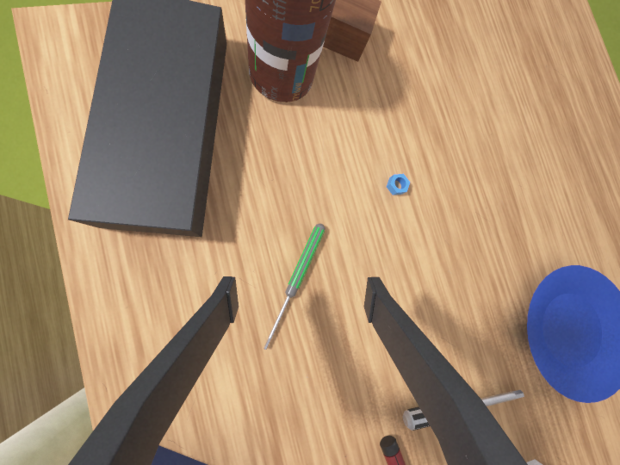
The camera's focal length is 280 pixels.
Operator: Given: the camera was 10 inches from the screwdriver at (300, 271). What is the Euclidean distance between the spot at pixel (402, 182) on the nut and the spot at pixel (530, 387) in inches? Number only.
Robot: 9.9
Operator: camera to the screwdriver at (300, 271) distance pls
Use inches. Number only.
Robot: 10
